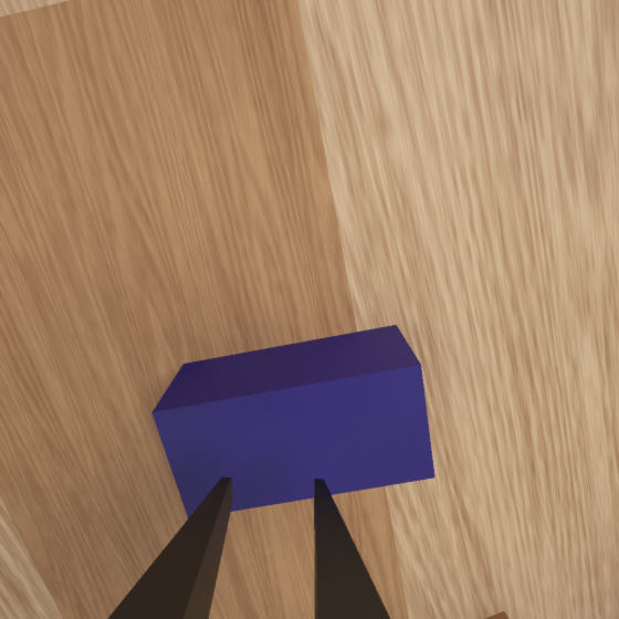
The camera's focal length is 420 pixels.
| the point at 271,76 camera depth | 17.2 cm |
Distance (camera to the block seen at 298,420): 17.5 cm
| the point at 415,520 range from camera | 25.1 cm |
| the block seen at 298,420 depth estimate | 17.5 cm |
